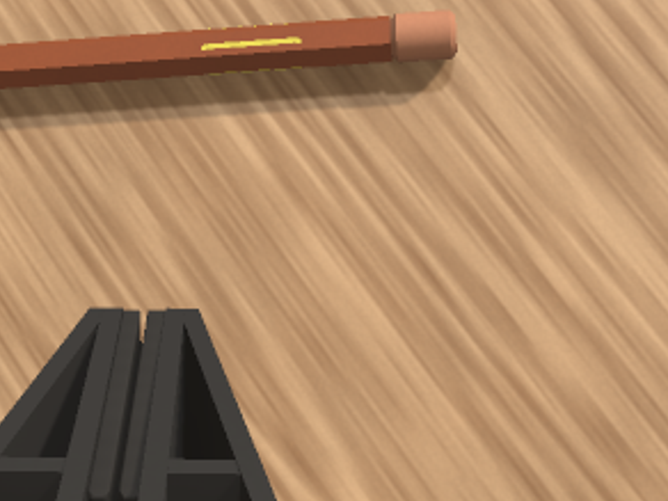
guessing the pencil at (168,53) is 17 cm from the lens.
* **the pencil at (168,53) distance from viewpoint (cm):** 23
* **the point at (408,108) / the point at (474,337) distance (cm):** 4
